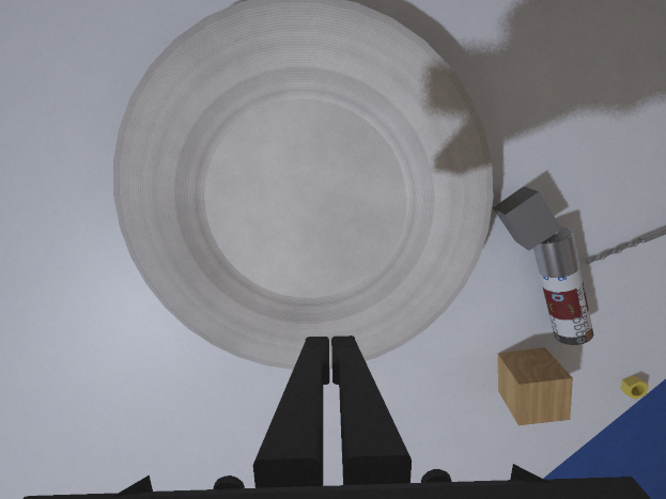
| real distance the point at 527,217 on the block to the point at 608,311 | 99 millimetres. |
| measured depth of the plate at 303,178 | 208 millimetres. |
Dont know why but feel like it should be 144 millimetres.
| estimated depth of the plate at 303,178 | 208 millimetres. |
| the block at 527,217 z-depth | 200 millimetres. |
